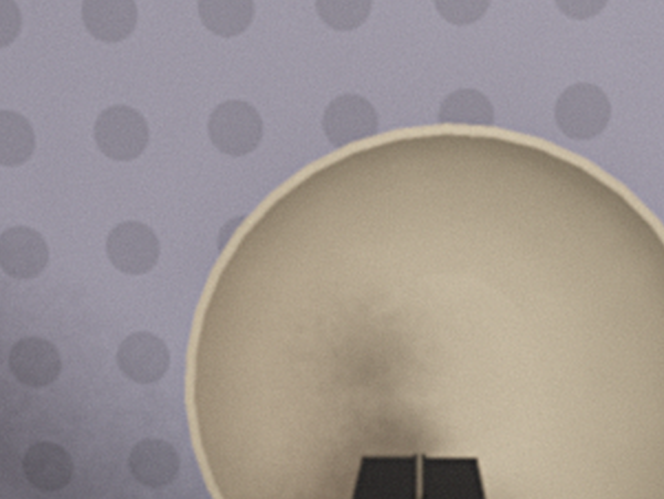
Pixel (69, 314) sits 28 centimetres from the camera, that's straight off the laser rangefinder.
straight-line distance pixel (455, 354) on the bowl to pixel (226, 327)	9.2 centimetres
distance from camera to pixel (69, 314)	28 centimetres
